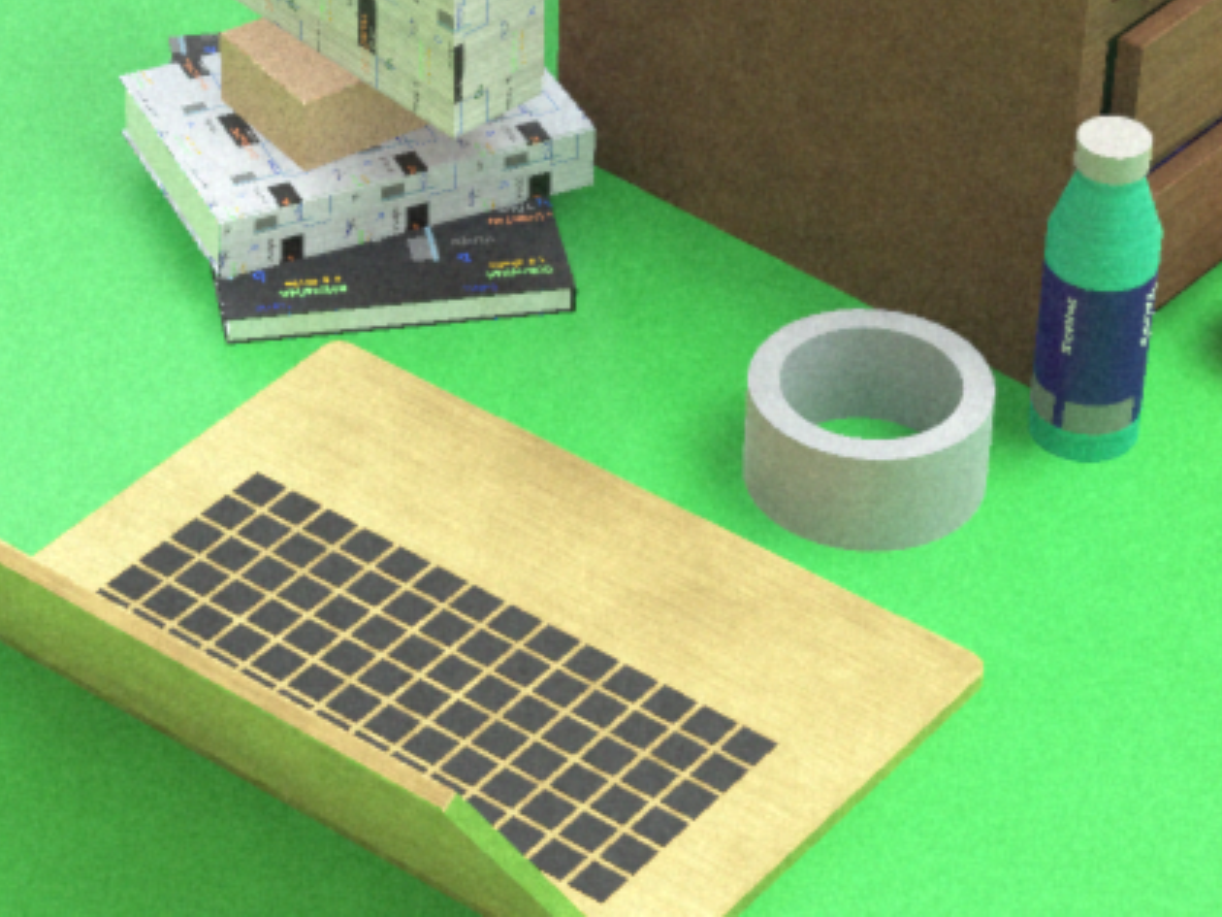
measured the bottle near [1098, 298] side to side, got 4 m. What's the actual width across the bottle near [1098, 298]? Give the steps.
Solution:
4 m can't be right, so I'll go by the picture.
Depth: about 182.6 cm
Opposite edges: (1044, 283), (1154, 295)
Apparent size = sqrt((1154 - 1044)^2 + (295 - 283)^2) = 111 px
Focal length: about 4460 px
True size = depth * apparent size / focal length = 182.6 * 111 / 4460 = 4.5 cm
